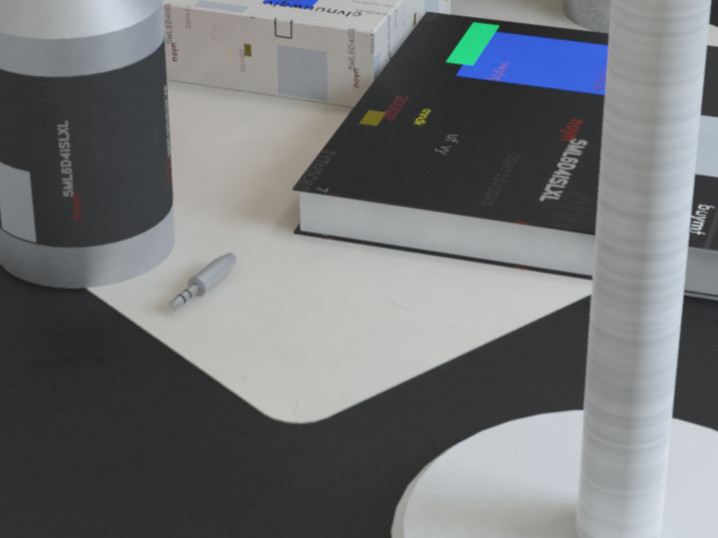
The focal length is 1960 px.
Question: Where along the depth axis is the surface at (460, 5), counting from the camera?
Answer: About 83.8 cm.

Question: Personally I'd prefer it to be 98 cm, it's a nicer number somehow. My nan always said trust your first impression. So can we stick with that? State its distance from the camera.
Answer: About 83.8 cm.

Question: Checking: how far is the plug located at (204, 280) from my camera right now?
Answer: About 62.4 cm.

